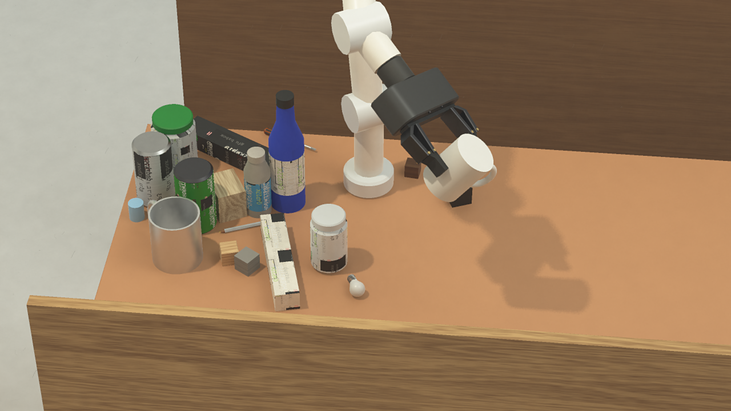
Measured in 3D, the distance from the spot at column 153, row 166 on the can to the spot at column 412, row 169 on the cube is 45 centimeters.
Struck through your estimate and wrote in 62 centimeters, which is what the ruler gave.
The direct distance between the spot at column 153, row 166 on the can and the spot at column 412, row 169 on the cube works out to 62 centimeters.
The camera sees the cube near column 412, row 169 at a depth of 431 centimeters.
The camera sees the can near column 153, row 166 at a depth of 416 centimeters.
